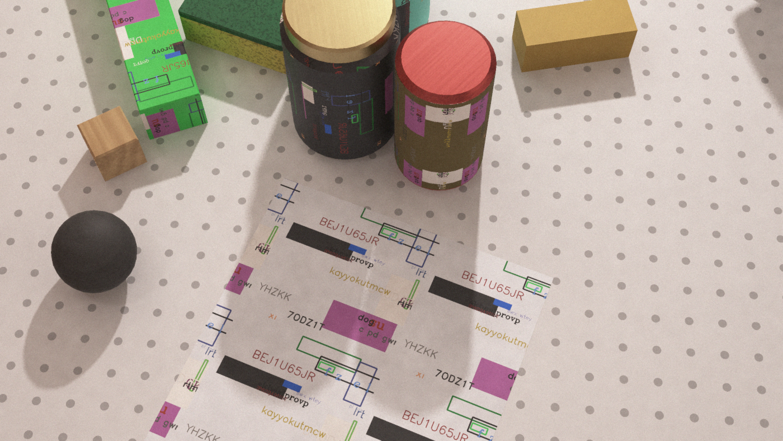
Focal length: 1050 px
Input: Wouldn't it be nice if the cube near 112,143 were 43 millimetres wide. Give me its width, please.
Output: It measures about 33 millimetres.
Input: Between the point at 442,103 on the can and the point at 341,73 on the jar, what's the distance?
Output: Somewhere around 70 millimetres.
